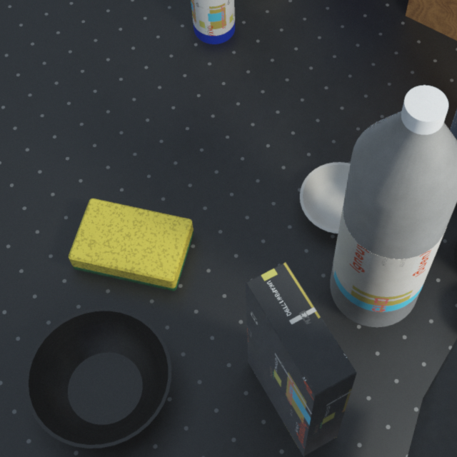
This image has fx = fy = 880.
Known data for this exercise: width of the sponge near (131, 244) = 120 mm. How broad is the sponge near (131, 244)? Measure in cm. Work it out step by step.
True span = 12.0 cm (your figure)
No estimate is needed, so the answer is 12.0 cm.
